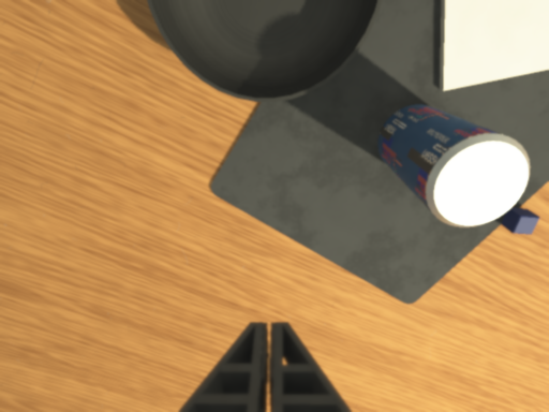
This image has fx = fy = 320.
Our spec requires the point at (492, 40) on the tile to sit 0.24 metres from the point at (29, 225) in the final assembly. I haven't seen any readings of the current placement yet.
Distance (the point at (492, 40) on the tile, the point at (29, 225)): 0.5 metres
